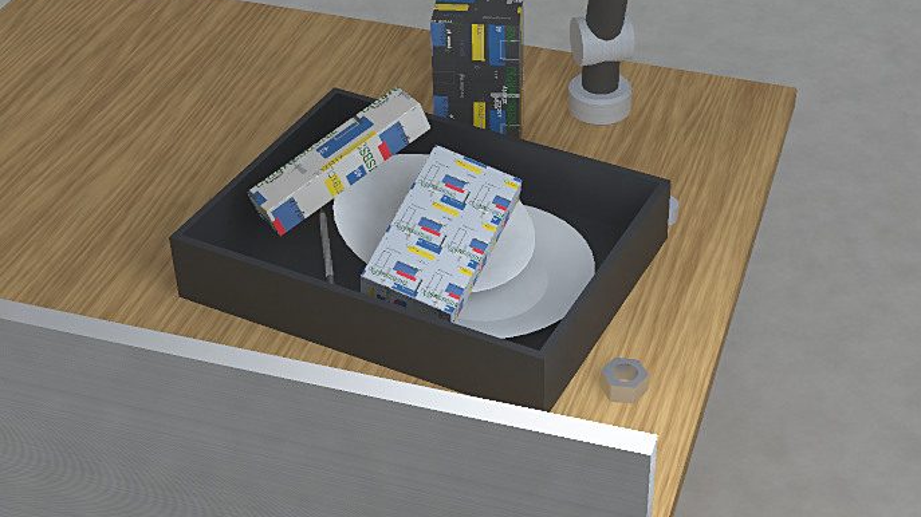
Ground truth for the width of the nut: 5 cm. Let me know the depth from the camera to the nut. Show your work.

Physical span = 5.0 cm (as stated)
Opposite edges: (601, 378), (648, 383)
Span in the image = sqrt((648 - 601)**2 + (383 - 378)**2) = 47 px
Focal length ~ 1560 px
Depth = focal length * physical span / span in the image = 1560 * 5.0 / 47 = 166.0 cm
